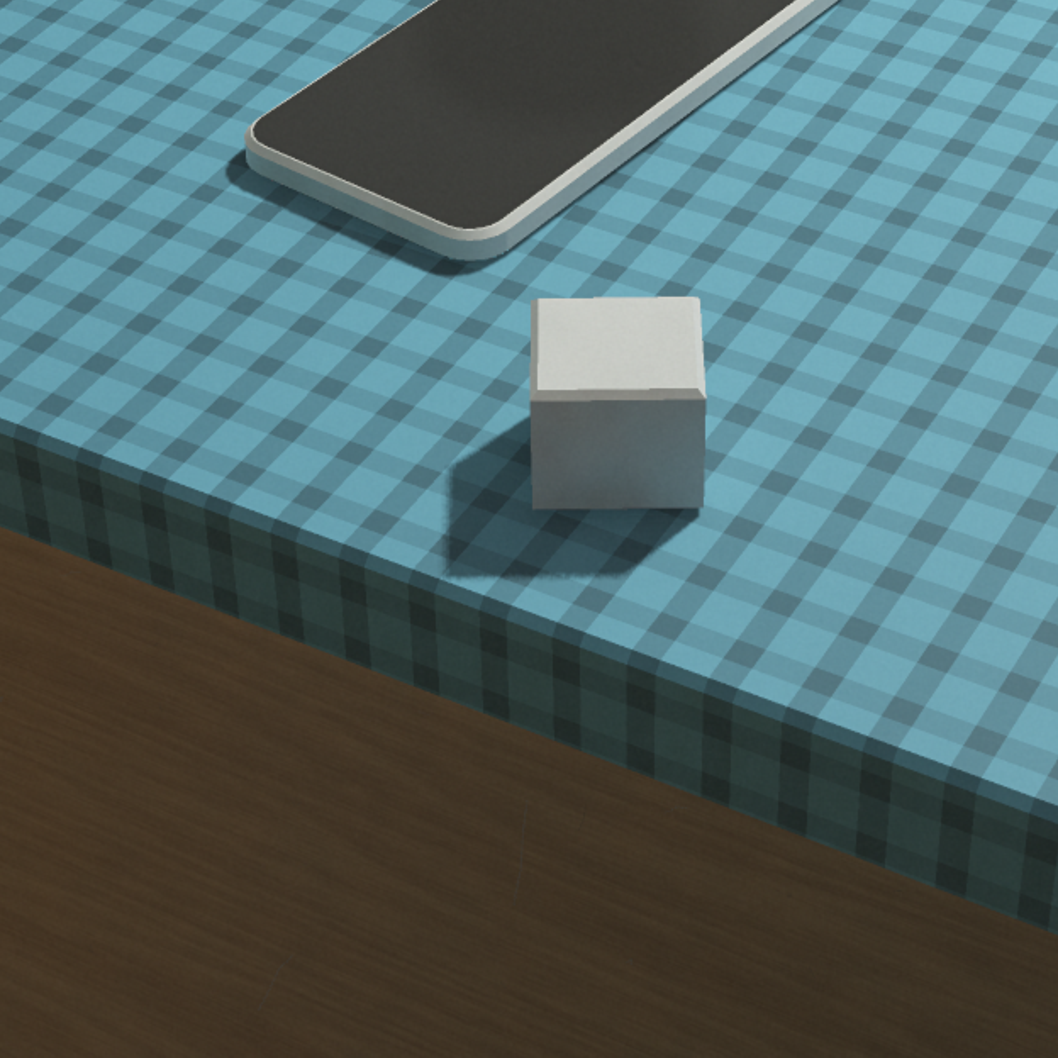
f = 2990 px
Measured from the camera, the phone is 66.8 cm away.
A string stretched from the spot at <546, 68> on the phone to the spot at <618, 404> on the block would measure 14.6 cm.
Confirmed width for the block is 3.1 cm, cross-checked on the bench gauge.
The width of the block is 3.1 cm.
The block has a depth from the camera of 53.8 cm.
